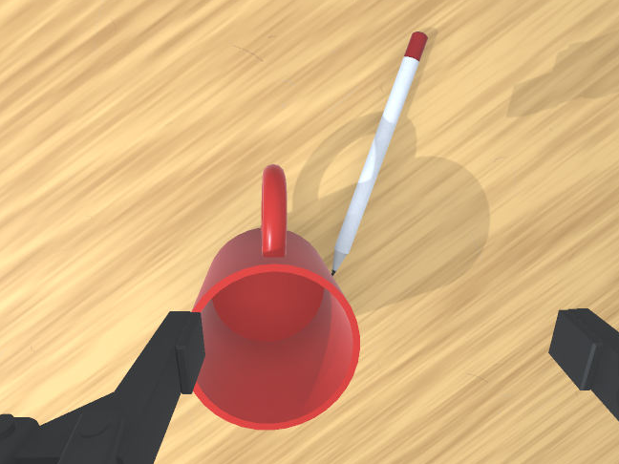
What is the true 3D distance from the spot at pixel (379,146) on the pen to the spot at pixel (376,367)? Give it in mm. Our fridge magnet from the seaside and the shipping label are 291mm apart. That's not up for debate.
136mm
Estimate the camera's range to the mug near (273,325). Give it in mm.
246mm
